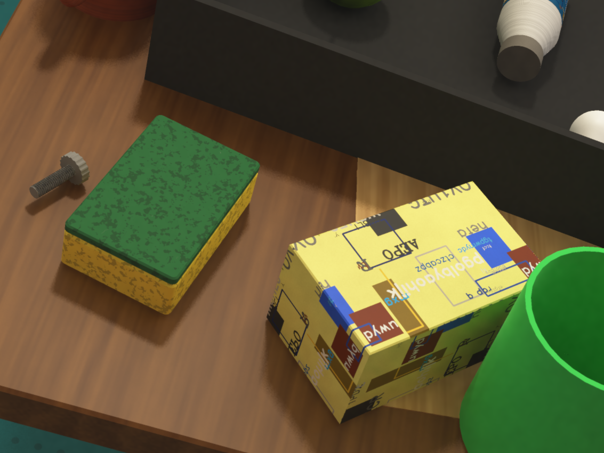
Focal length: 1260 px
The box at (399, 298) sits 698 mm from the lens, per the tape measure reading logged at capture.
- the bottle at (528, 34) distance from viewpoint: 931 mm
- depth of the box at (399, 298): 698 mm
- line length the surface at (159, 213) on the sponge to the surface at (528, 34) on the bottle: 339 mm
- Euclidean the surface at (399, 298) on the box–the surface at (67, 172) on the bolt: 230 mm
